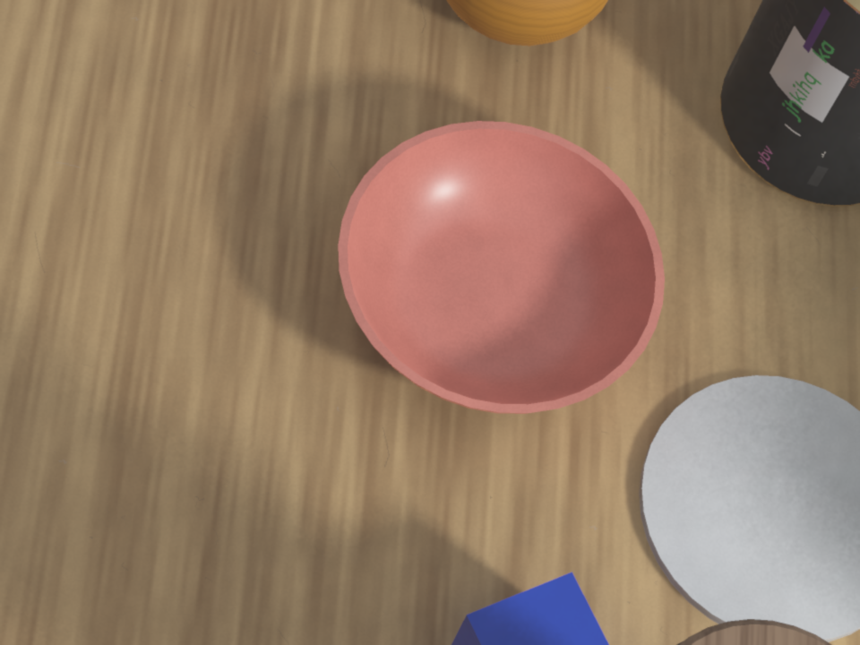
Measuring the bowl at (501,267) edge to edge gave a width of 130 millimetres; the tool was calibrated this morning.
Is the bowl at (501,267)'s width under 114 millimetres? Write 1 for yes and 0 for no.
0
